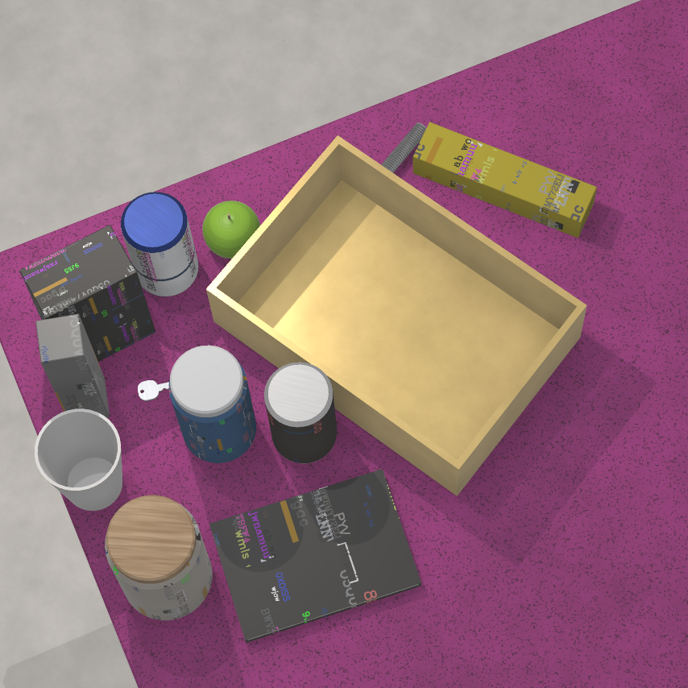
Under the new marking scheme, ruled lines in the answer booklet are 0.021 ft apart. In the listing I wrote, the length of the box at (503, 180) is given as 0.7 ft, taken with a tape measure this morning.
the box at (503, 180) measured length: 0.7 ft
